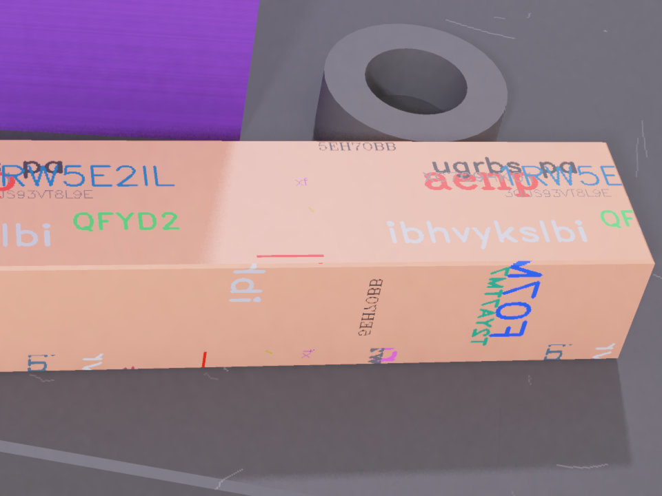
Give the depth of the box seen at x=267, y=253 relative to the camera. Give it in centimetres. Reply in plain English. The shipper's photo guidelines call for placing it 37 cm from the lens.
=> It's roughly 43.5 cm from the lens.
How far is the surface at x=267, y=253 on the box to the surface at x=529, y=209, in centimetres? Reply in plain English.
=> It comes to 7.6 cm.
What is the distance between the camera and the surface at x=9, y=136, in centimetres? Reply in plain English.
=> I'd say 51.1 cm.
